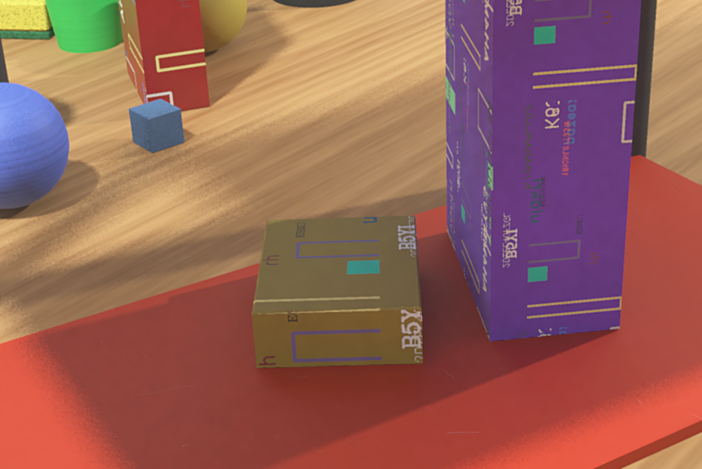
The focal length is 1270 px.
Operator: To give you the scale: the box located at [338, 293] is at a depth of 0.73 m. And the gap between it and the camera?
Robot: 0.73 m
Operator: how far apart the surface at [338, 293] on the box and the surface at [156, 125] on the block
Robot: 0.352 m
